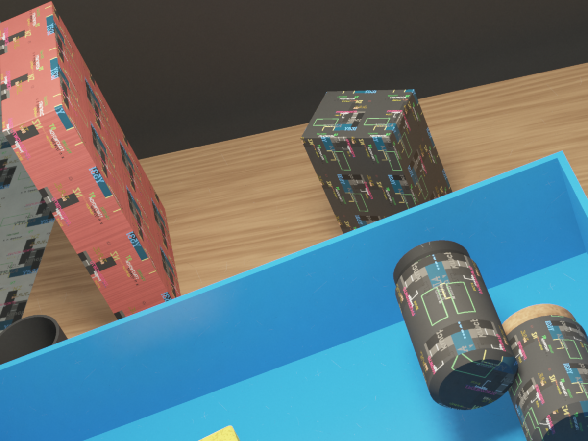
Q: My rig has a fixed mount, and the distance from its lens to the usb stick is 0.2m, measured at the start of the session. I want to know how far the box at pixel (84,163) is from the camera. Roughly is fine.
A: ~1.34m
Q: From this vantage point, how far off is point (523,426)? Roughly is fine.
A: ~1.16m
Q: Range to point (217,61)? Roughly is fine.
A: ~1.68m
